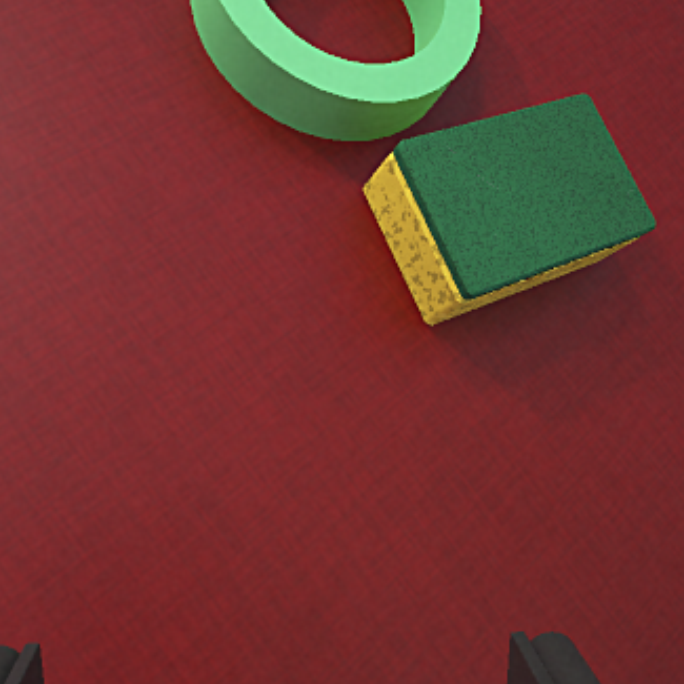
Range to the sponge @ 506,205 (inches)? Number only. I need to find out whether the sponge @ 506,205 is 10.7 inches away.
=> 9.8
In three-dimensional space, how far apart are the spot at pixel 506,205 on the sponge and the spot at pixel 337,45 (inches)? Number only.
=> 3.8
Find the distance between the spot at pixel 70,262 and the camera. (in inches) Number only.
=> 8.6
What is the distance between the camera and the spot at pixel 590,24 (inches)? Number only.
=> 13.4
